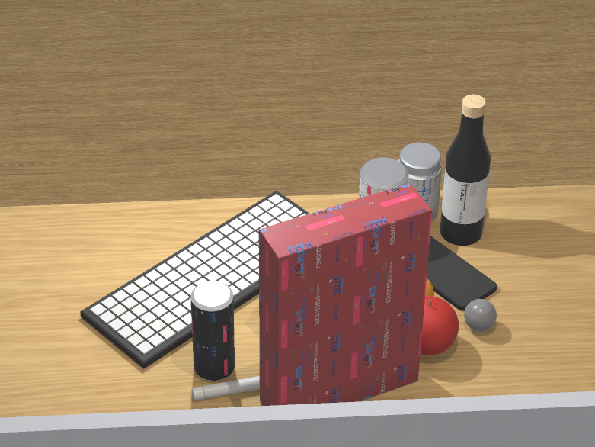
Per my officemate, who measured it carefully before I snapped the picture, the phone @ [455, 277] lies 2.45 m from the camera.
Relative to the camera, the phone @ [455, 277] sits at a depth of 2.45 m.
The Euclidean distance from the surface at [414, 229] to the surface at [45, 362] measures 0.56 m.
